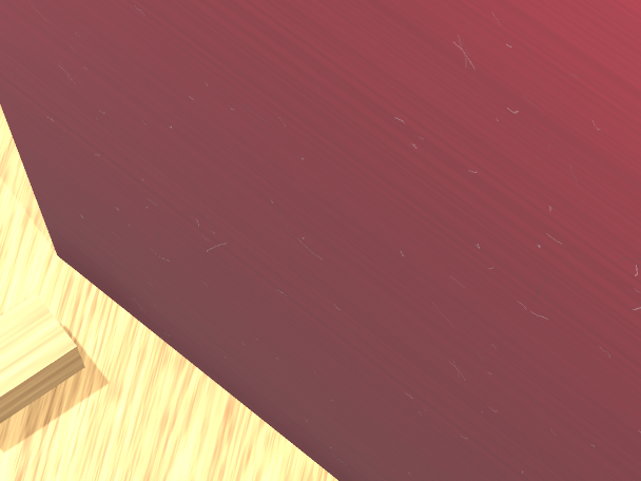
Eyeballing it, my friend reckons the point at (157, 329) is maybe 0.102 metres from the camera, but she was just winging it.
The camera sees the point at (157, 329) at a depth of 0.924 metres.
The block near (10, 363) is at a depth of 0.904 metres.
